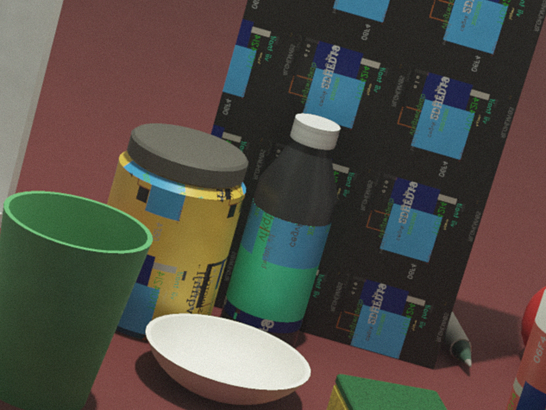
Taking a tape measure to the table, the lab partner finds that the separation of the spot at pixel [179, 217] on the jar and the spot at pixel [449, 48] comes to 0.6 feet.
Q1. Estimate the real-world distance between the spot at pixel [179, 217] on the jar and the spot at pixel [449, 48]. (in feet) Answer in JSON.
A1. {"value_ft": 0.6}

